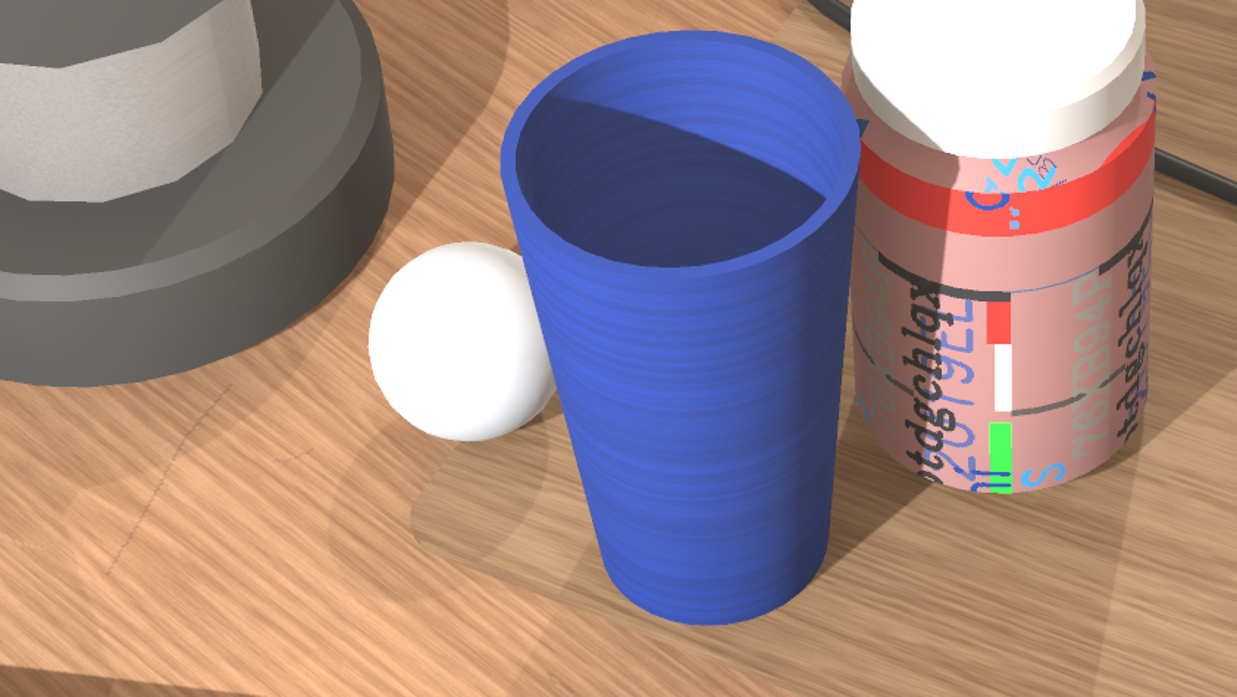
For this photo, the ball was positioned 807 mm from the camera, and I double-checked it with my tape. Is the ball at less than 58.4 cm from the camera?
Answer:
no
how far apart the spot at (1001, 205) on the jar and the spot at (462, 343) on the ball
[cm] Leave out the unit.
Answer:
12.7
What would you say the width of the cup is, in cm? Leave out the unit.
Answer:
6.1
